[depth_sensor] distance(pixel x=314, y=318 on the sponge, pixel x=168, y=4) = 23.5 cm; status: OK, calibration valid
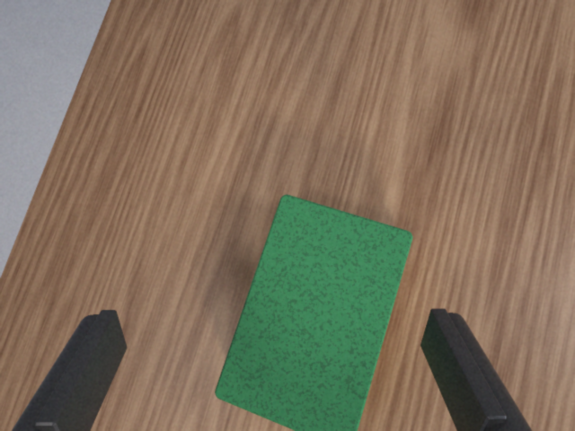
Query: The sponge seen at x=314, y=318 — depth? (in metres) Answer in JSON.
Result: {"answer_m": 0.172}
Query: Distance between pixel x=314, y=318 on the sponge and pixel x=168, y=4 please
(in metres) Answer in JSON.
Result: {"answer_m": 0.235}
